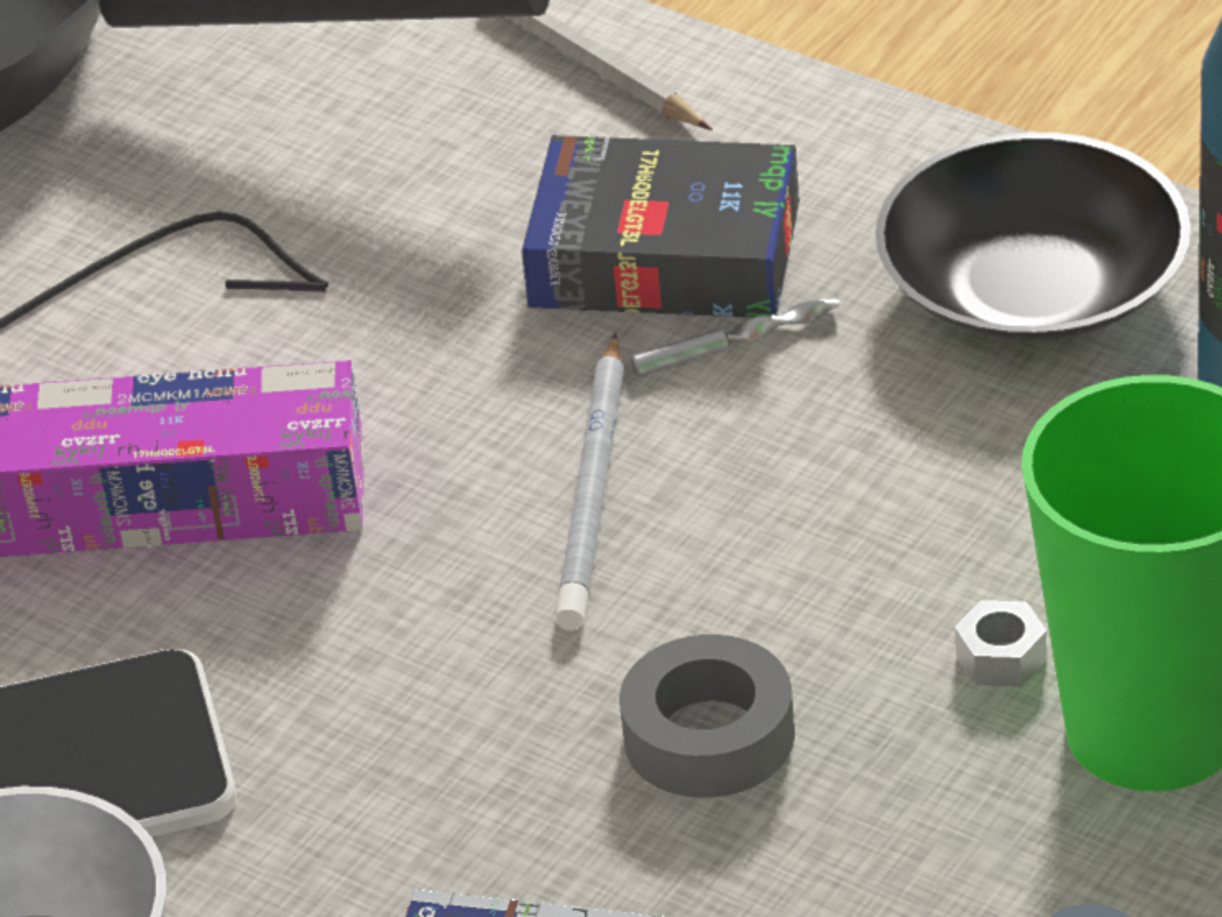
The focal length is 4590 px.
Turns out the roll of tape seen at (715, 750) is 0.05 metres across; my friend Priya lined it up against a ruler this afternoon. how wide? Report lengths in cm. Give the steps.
Physical size: about 5.0 cm (from the question)
Answer: 5.0 cm
